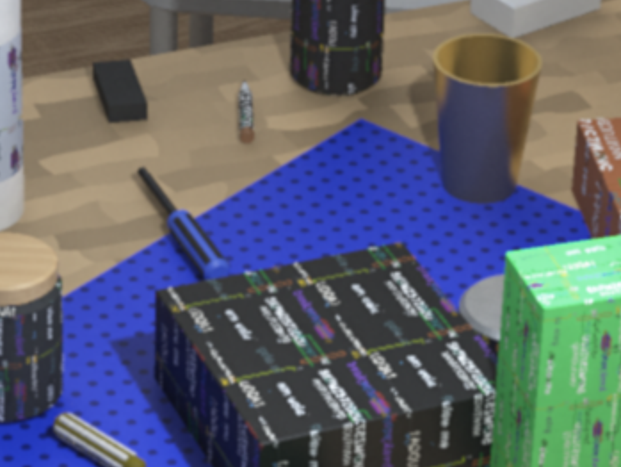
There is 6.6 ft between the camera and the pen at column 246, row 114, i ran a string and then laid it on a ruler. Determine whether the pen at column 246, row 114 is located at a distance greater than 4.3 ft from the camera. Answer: Yes
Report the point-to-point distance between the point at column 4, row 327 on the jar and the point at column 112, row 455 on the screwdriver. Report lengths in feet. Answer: Roughly 0.3 ft
